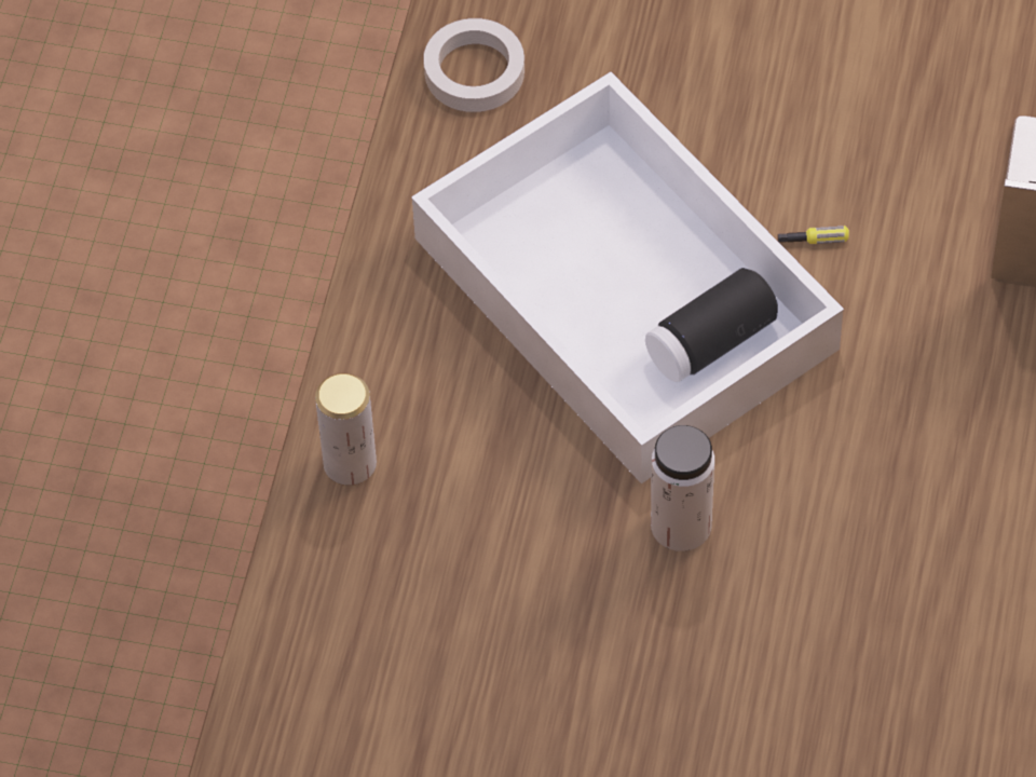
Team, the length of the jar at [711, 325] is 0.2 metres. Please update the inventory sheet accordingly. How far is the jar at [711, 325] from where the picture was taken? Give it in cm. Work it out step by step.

True span = 20.0 cm (from the question)
Opposite edges: (654, 363), (770, 286)
Apparent span = sqrt((770 - 654)^2 + (363 - 286)^2) = 139 px
Focal length ≈ 3840 px
Depth = focal length * true span / apparent span = 3840 * 20.0 / 139 = 552.5 cm
